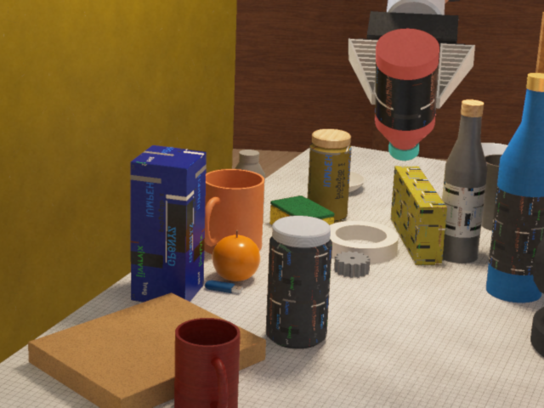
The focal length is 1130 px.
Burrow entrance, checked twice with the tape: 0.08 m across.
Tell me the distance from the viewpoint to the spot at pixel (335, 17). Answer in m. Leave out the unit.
4.8

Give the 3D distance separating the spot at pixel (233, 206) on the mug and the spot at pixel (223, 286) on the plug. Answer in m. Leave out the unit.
0.14

